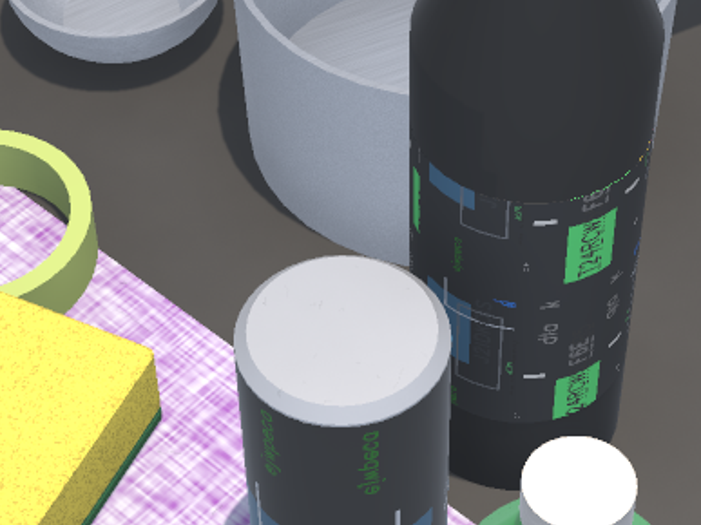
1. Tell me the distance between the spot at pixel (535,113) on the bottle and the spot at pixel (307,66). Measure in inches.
around 6.6 inches
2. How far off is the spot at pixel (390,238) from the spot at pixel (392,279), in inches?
around 6.2 inches
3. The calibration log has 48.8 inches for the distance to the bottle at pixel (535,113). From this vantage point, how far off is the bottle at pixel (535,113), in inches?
48.8 inches
